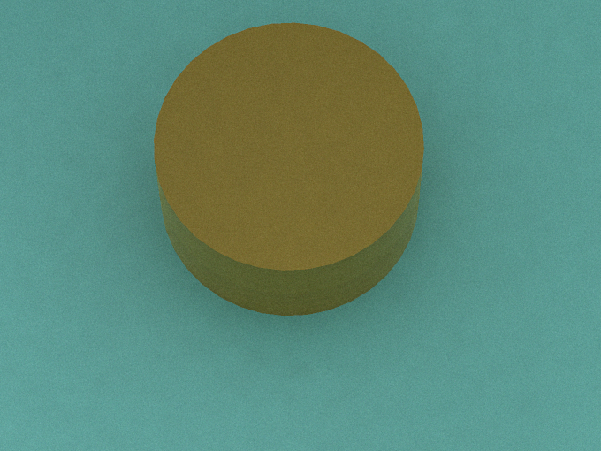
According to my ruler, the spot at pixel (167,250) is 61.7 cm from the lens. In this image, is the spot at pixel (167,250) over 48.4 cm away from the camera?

Yes.

